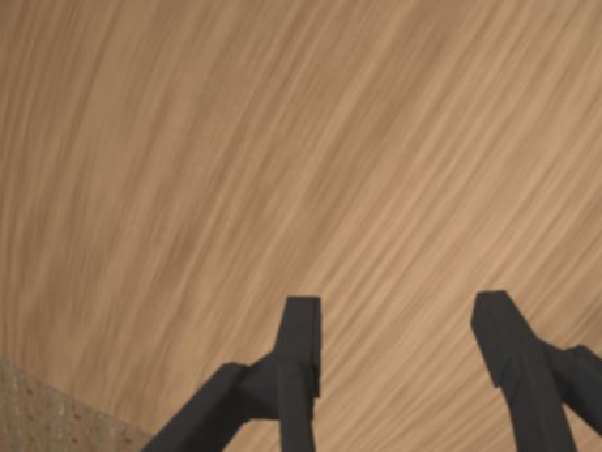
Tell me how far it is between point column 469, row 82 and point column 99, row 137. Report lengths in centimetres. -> 20.3 cm
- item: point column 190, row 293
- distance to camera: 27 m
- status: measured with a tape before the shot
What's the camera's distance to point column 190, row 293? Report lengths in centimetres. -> About 26.6 cm, going by the photo. Is 27 m a typo?
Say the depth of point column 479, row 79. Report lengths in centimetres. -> 19.5 cm
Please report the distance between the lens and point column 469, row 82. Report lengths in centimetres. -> 19.7 cm
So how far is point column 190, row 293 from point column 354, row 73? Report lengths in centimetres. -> 16.7 cm
